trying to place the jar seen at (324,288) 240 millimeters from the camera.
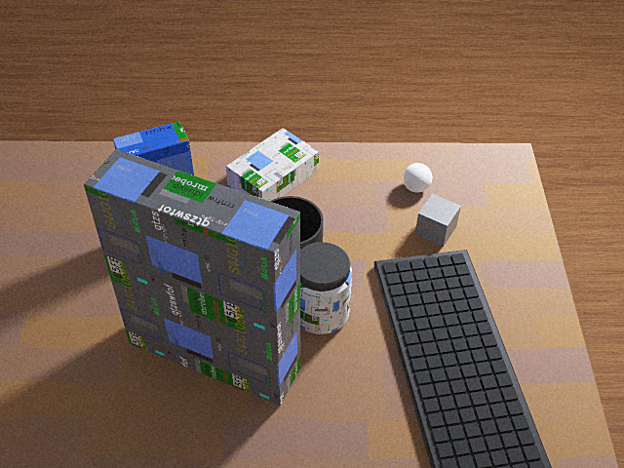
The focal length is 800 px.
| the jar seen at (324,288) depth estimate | 947 millimeters. |
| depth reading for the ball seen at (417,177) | 1157 millimeters. |
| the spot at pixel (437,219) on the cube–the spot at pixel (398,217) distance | 77 millimeters. |
